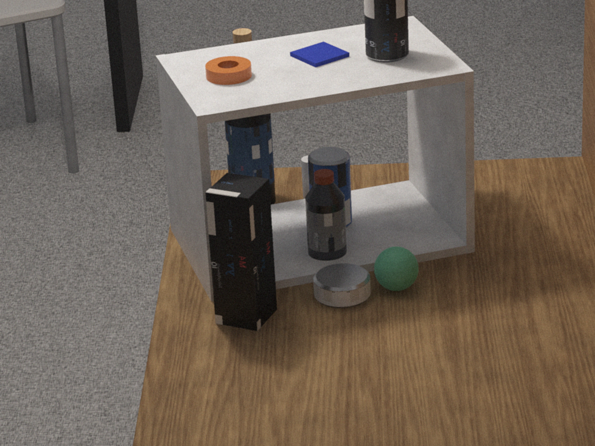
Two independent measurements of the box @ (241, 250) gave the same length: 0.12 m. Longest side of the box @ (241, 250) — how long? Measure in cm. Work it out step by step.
Physical span ≈ 12.0 cm, as given
So the length is 12.0 cm.
